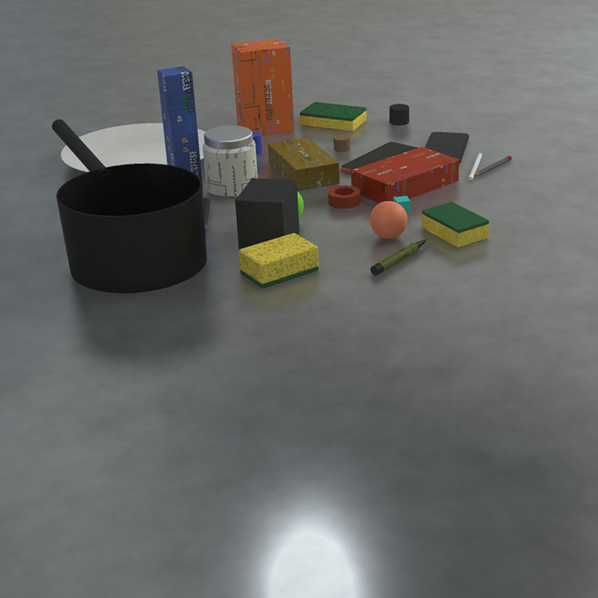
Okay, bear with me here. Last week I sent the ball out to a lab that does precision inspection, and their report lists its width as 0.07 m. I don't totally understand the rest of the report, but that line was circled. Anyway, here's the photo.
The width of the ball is 0.07 m.
